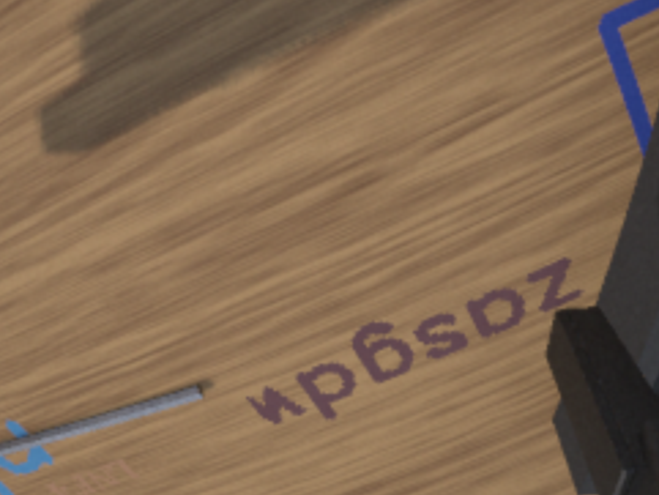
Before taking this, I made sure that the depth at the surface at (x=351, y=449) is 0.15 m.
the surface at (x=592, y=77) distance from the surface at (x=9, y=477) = 0.124 m
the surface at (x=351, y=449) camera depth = 0.15 m
